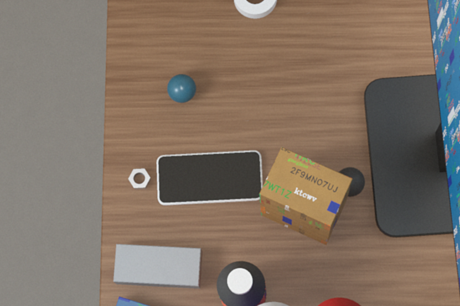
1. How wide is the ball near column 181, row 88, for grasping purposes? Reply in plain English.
0.04 metres
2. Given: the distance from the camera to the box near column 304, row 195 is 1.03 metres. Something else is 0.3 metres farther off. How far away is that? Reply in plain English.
That would be 1.33 metres.
